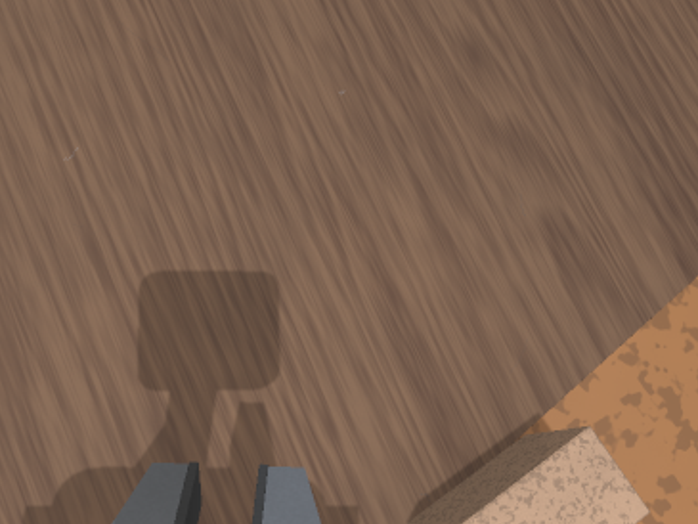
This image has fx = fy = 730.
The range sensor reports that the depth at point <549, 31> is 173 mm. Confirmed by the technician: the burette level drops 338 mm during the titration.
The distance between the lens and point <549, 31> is 173 mm.
